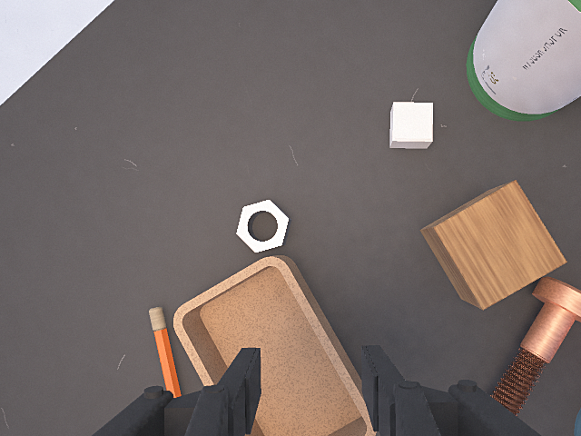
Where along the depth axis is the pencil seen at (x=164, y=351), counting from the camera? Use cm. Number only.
26.2
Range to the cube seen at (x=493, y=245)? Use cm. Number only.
20.7
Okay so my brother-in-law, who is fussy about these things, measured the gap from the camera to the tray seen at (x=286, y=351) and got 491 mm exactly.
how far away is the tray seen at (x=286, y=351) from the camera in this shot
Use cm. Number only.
49.1
